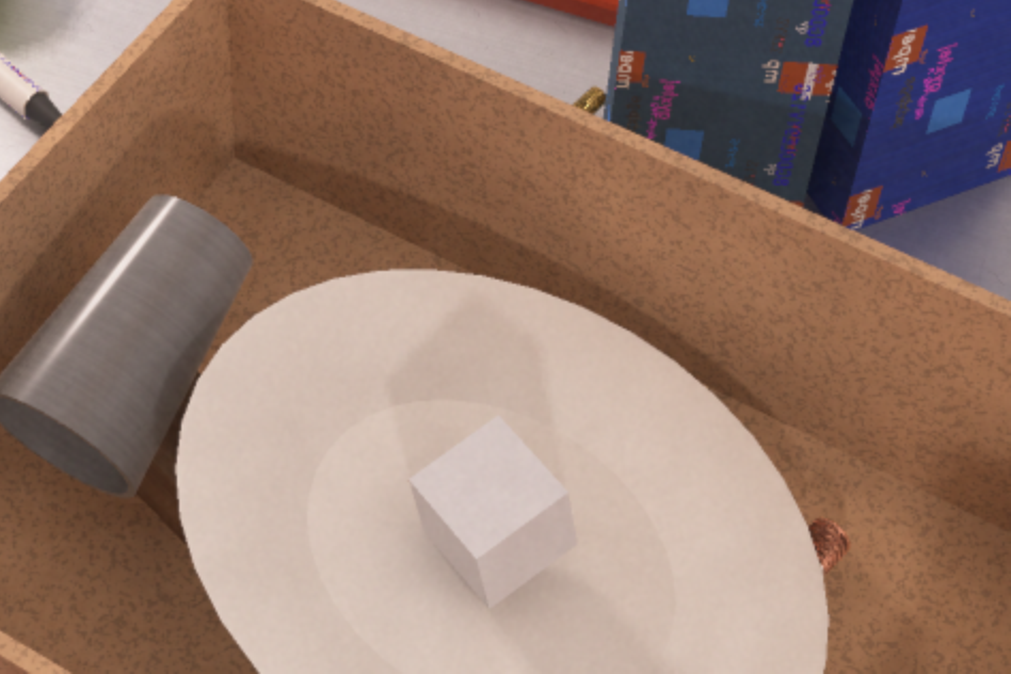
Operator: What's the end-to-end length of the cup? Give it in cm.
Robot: Around 11.2 cm.
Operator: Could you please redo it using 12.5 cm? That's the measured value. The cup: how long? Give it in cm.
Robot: 12.5 cm.
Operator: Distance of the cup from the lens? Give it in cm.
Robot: Around 91.2 cm.
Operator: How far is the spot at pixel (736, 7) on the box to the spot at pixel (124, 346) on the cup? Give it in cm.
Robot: Around 30 cm.
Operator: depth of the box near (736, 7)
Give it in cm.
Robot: Around 98 cm.
